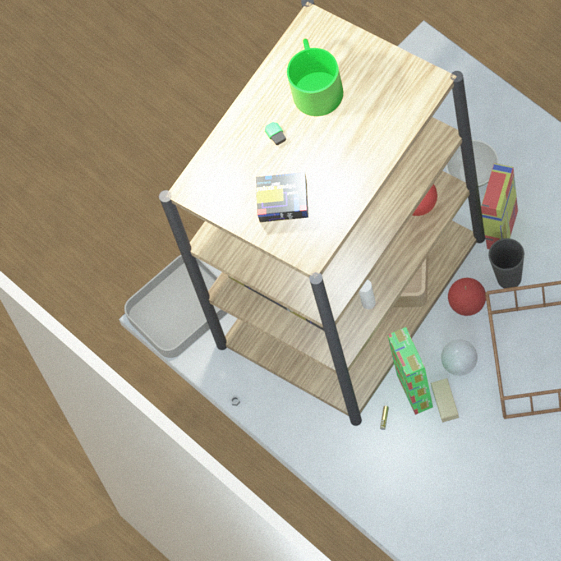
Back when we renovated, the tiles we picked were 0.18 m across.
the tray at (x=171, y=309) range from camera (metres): 4.7
